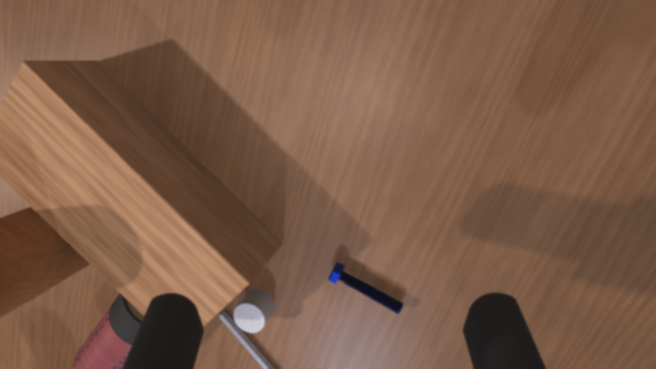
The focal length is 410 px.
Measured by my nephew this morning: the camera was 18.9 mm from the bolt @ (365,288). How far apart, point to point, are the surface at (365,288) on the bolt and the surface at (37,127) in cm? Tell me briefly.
roughly 15.3 centimeters
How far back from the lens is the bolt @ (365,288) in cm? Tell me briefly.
That 18.9 mm doesn't fit this picture. I'd estimate 18.9 centimeters.
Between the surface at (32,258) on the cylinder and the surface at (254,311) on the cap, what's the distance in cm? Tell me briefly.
Looks like 9.5 centimeters.
